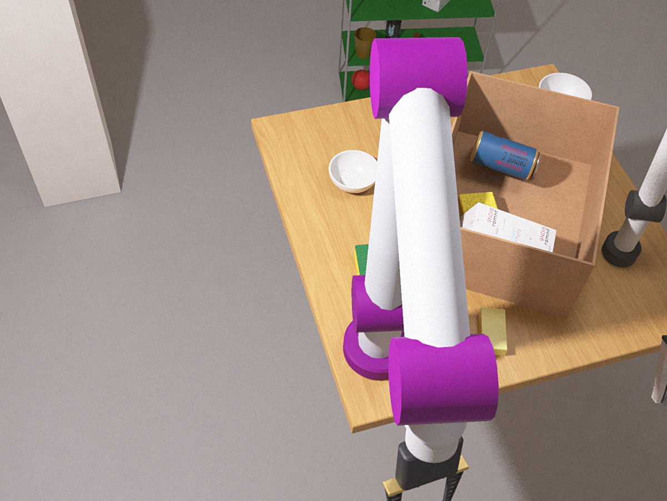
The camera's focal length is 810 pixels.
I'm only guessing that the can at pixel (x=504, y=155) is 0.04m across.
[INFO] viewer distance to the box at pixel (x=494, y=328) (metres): 1.45
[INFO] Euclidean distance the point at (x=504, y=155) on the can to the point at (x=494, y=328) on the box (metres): 0.36
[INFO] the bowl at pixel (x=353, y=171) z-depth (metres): 1.68
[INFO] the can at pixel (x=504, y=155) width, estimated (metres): 0.06
